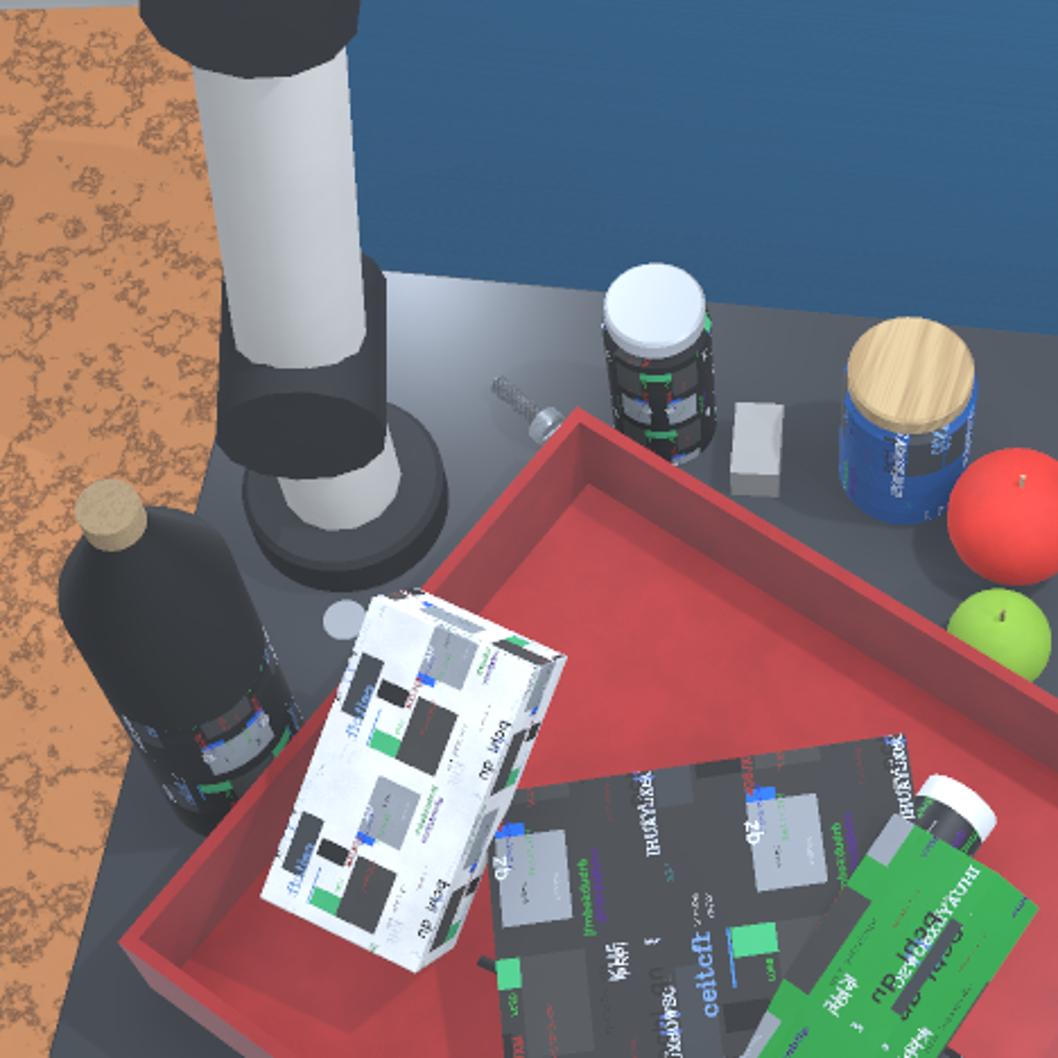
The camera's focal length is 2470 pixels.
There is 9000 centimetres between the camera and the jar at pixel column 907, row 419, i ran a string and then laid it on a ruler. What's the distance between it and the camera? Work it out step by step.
9000 centimetres can't be right, so I'll go by the picture.
Actual size ≈ 7.5 cm
Edge pixels: (843, 418), (974, 422)
Size in pixels = √((974 − 843)² + (422 − 418)²) = 131 px
Depth = focal length × actual size / size in pixels = 2470 × 7.5 / 131 = 141.4 cm
